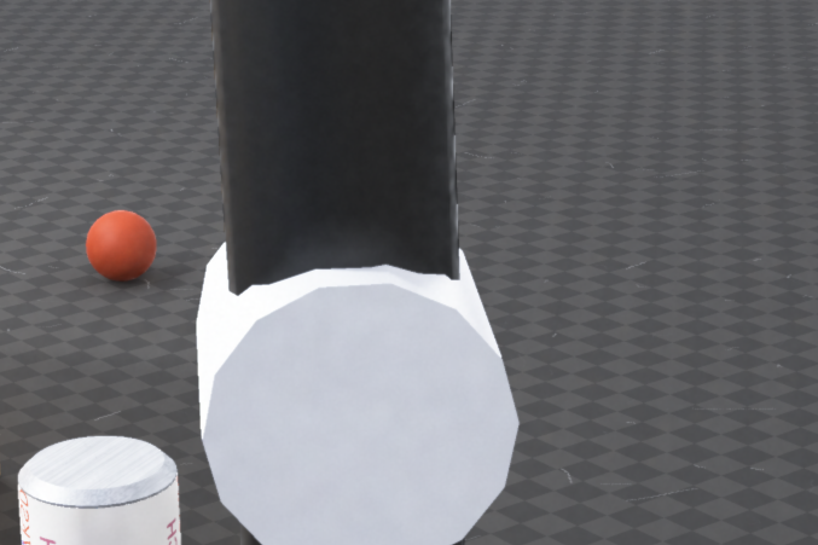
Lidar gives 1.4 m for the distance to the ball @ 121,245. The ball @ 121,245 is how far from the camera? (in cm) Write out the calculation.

Distance = 140.0 cm (given)
So the depth is 140.0 cm.
